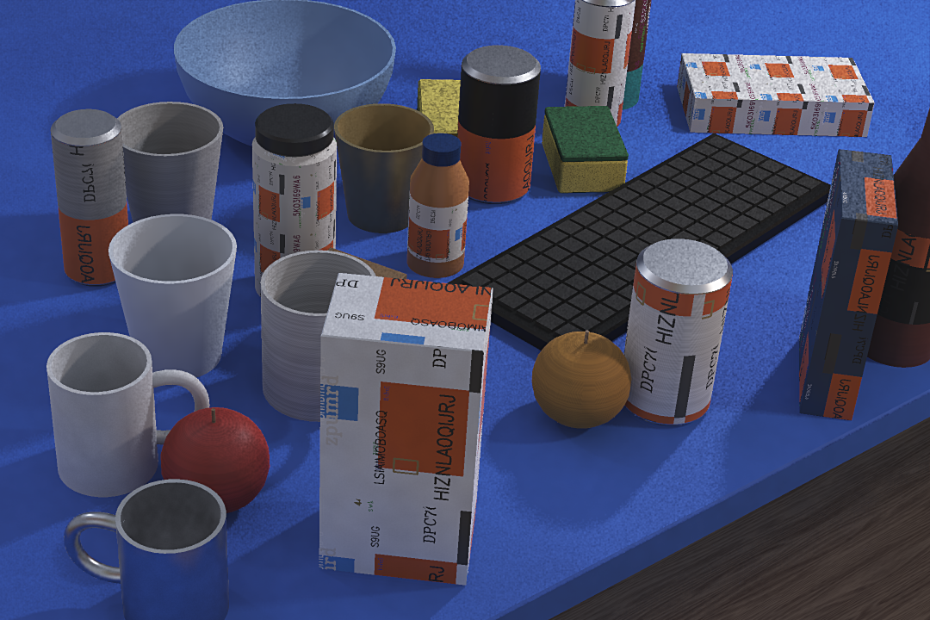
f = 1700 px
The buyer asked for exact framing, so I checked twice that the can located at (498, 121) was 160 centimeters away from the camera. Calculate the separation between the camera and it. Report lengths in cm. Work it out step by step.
Distance: about 160.0 cm (from the question)
So the depth is 160.0 cm.
